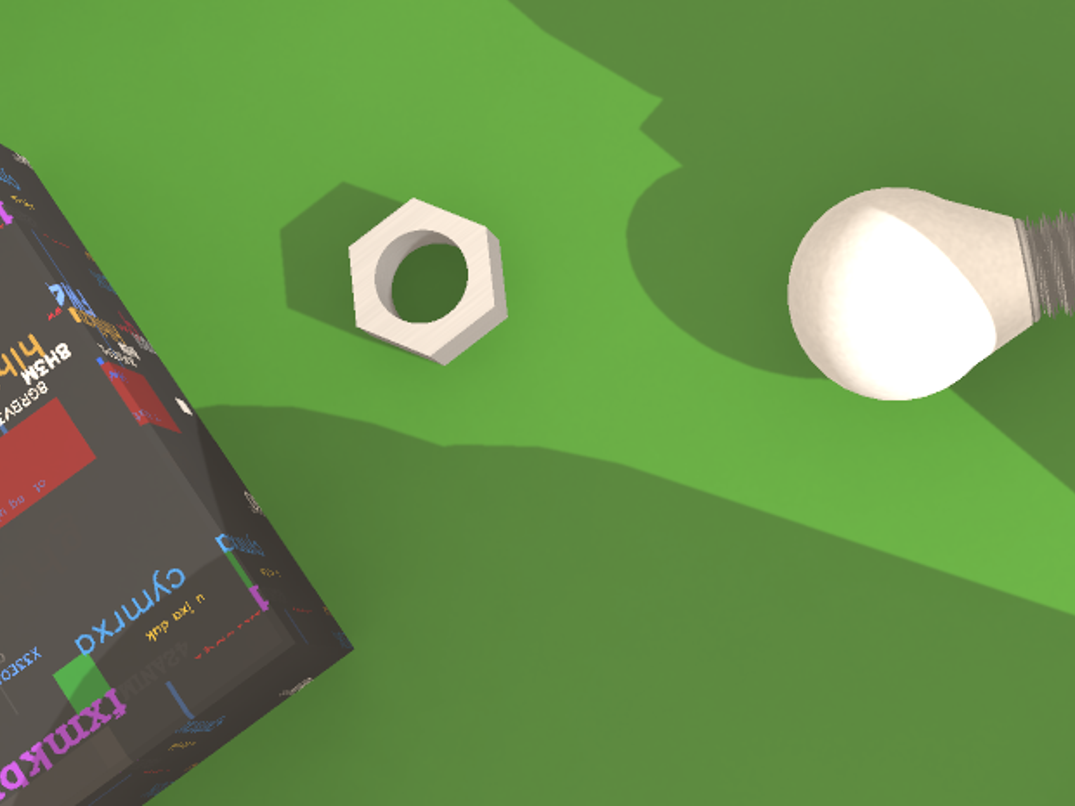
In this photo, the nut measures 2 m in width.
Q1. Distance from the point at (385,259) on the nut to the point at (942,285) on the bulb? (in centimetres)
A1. about 6.6 cm

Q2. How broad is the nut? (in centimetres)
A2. Roughly 2 cm. The 2 m figure must have the wrong number or unit.

